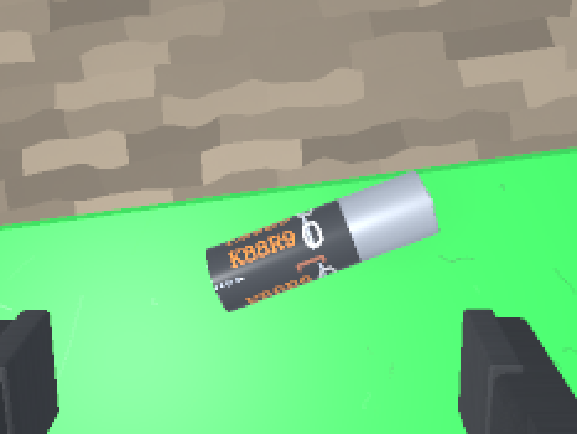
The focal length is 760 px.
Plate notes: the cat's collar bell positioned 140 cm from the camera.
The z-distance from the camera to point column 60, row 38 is 93.5 cm.
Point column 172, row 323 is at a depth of 24.9 cm.
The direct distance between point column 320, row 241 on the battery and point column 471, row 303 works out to 5.5 cm.
